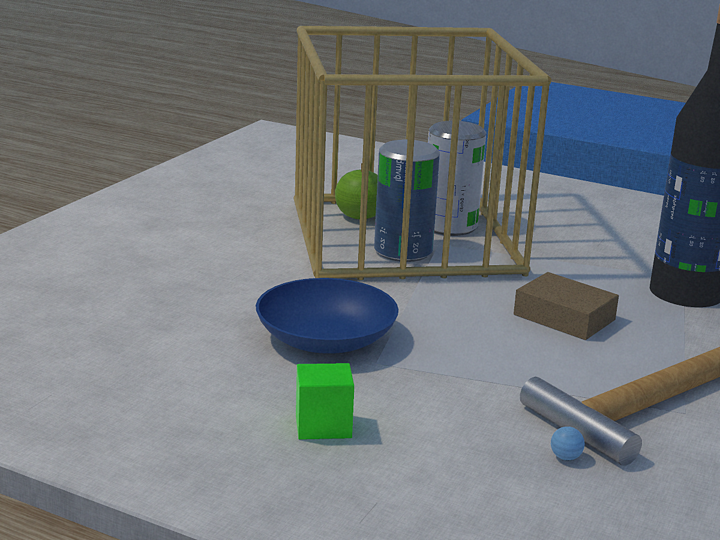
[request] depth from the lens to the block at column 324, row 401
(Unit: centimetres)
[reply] Around 88.5 centimetres
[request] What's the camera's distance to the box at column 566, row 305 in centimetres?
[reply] Around 108.1 centimetres
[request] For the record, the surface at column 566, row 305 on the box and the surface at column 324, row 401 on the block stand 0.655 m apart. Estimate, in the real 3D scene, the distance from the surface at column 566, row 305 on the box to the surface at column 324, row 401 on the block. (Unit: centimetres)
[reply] 65.5 centimetres
